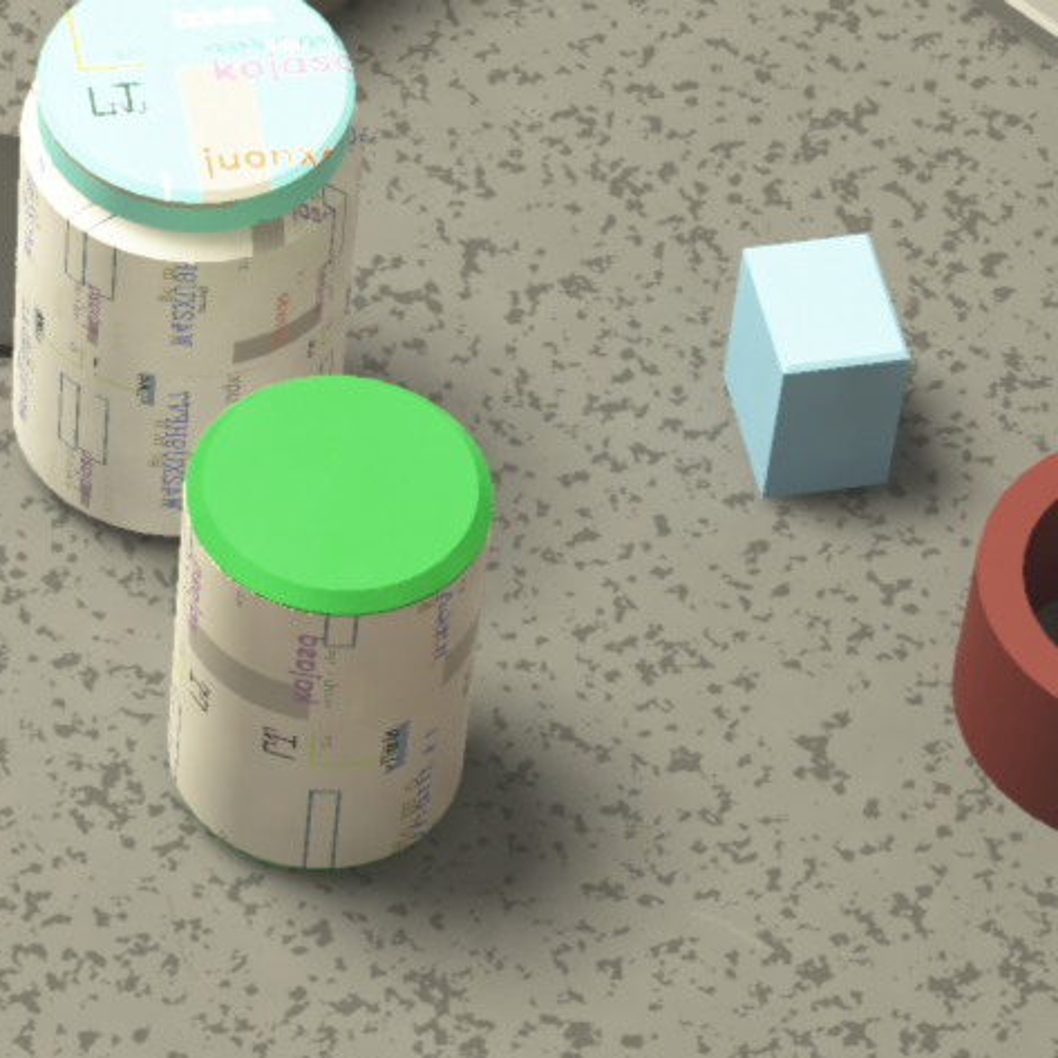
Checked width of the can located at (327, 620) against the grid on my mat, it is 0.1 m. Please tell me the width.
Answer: 0.1 m.
